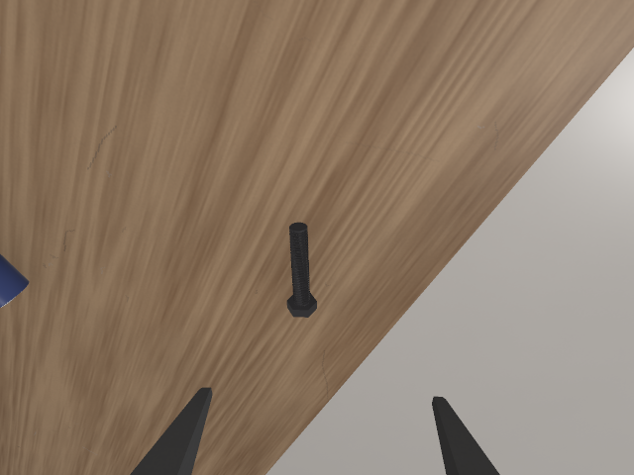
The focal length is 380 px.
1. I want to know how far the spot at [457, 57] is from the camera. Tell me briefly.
Depth: 3.7 in.
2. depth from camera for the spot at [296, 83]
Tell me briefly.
Approximately 3.9 in.
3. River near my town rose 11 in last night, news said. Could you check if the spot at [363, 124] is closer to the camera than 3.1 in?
No.
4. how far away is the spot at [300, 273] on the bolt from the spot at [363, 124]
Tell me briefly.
Estimated: 2 in.
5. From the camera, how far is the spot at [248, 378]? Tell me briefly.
Depth: 6.5 in.
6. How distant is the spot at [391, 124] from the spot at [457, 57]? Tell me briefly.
0.9 in
